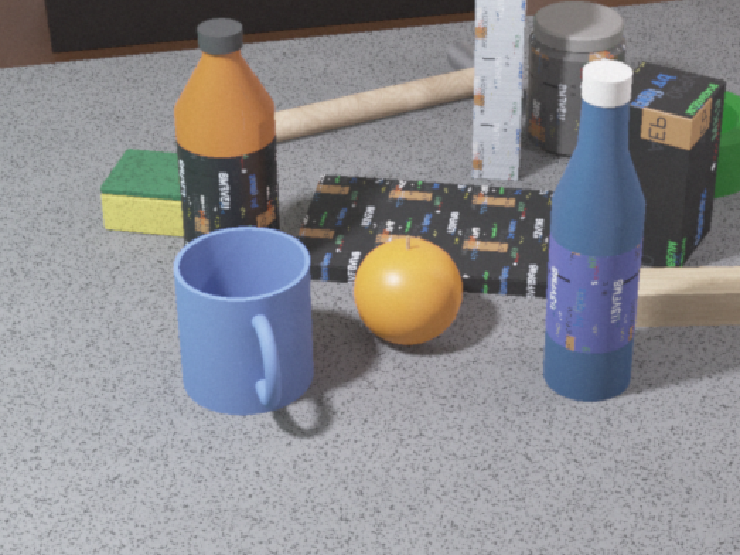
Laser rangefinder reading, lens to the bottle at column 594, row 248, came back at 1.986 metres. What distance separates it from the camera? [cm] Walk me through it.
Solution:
Depth = 198.6 cm (as stated)
There's nothing to calculate: the depth is 198.6 cm.
